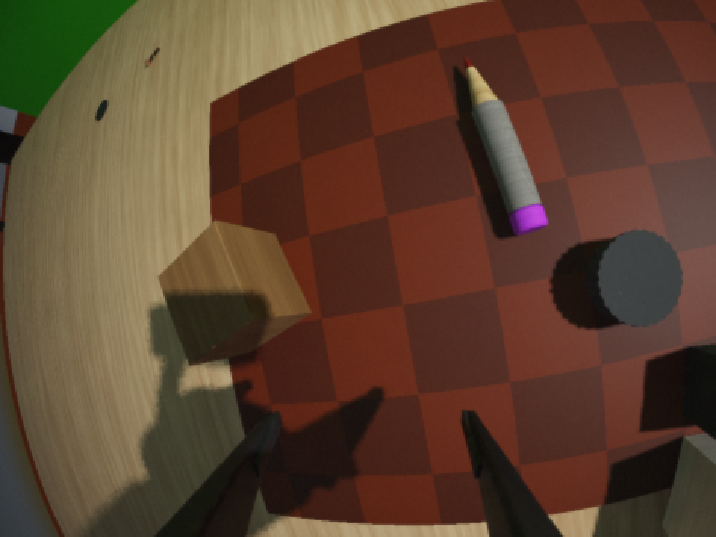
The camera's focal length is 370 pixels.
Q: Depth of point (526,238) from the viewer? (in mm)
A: 154 millimetres
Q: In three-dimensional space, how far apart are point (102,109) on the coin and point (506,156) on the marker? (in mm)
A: 410 millimetres
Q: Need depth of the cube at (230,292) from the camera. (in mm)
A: 153 millimetres
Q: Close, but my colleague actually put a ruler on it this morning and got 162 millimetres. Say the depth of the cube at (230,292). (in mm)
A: 162 millimetres
